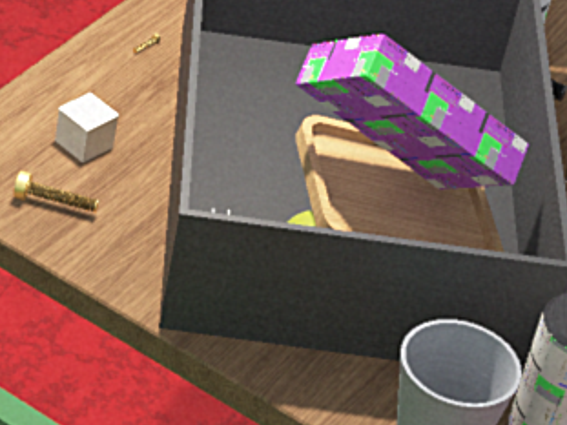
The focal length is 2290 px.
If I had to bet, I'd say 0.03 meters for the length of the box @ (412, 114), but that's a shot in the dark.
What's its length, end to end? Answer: 0.19 meters
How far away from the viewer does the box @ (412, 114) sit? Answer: 1.76 meters
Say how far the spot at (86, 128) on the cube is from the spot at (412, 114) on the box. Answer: 0.3 meters
